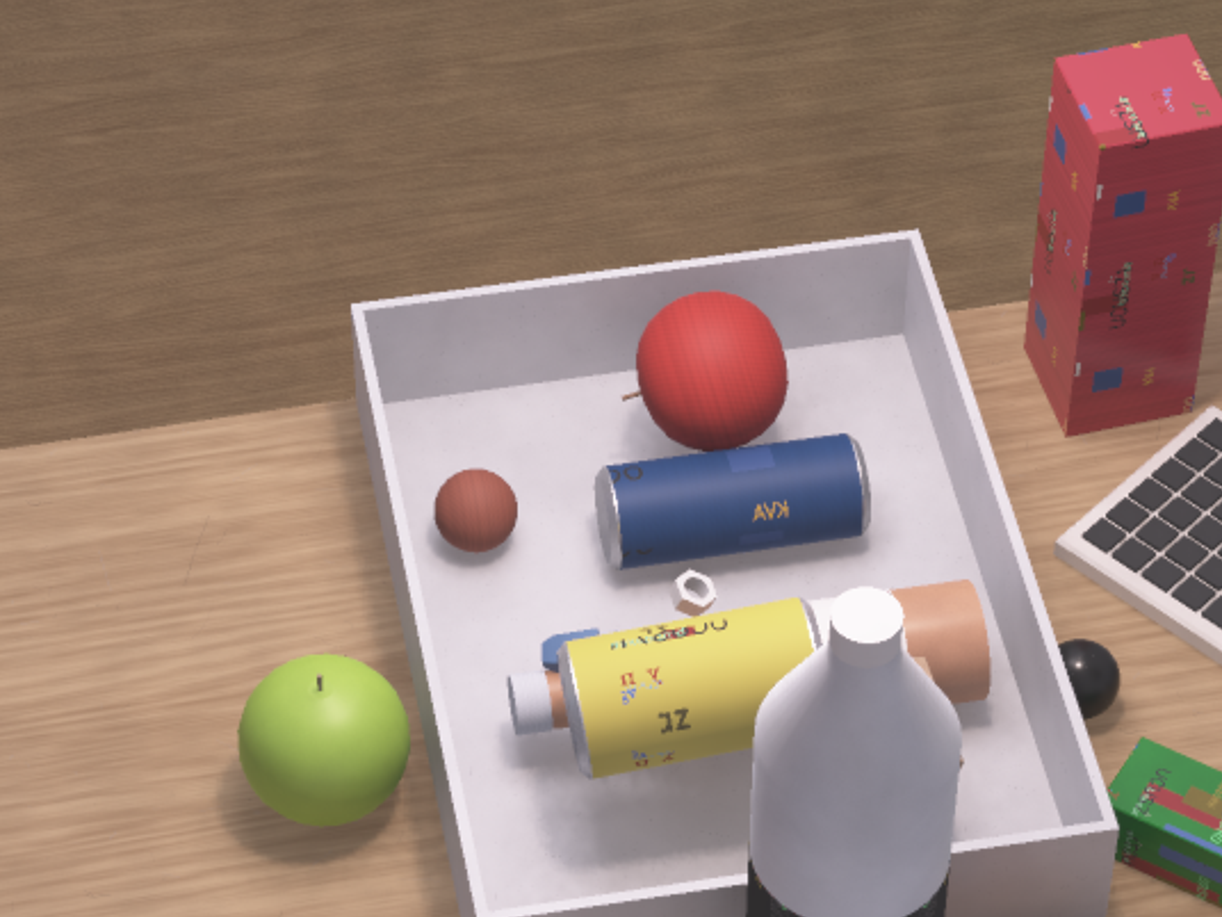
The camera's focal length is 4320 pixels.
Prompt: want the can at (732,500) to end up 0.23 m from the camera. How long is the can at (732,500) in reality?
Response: That's around 0.14 m.

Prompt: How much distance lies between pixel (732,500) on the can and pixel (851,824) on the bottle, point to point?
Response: roughly 0.39 m

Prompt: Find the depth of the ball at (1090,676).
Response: The ball at (1090,676) sits about 2.11 m away.

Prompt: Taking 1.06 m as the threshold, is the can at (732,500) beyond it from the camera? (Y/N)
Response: Y

